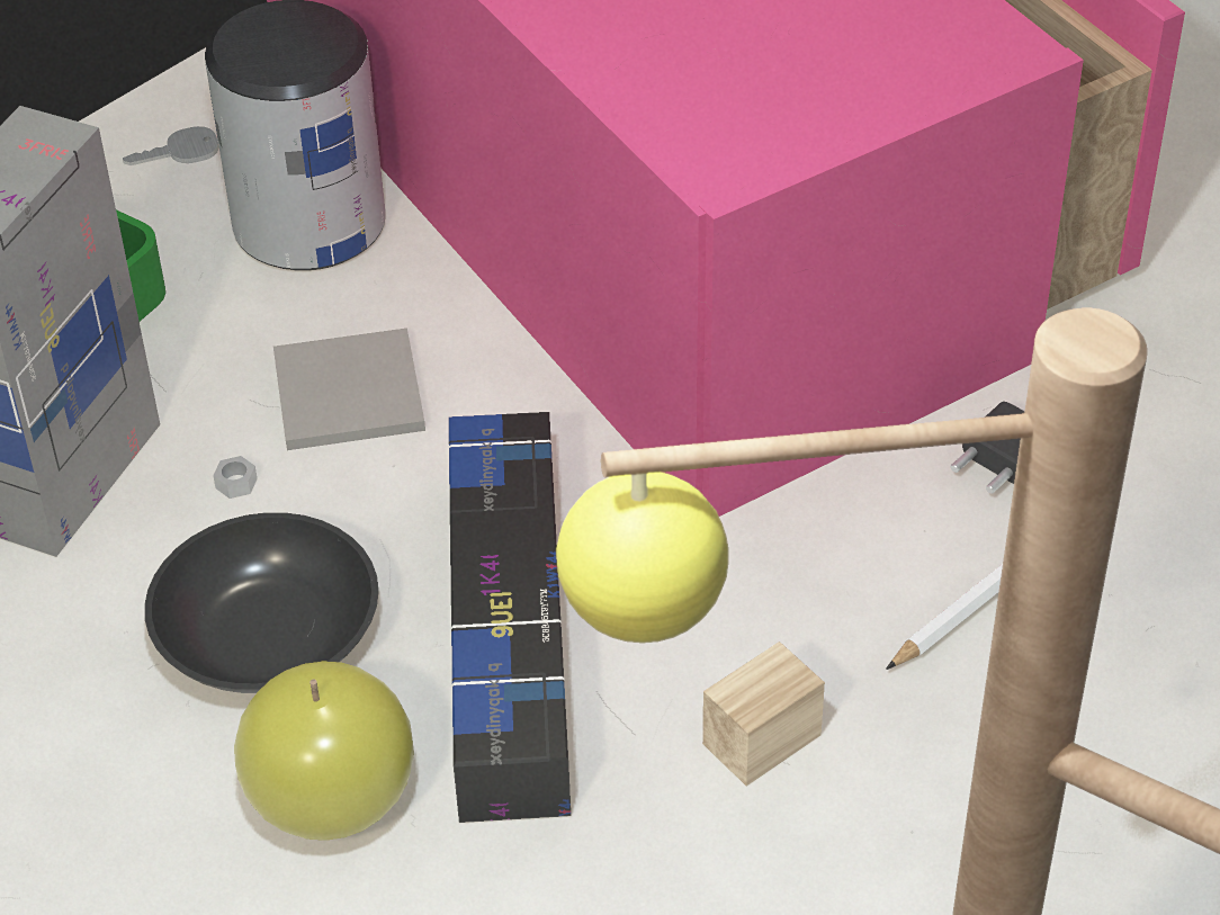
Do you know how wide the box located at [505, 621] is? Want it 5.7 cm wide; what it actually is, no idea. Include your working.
Depth ≈ 98.2 cm
Edge pixels: (451, 619), (559, 614)
Size in pixels = √((559 - 451)² + (619 - 614)²) = 108 px
Focal length ≈ 2480 px
Physical size = depth × size in pixels / focal length = 98.2 × 108 / 2480 = 4.3 cm
